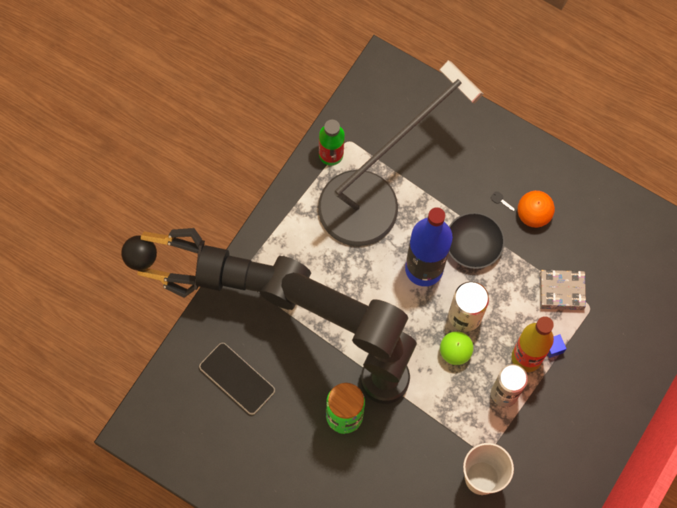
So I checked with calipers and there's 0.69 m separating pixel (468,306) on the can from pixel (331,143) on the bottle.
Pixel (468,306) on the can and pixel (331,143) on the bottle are 0.69 m apart.
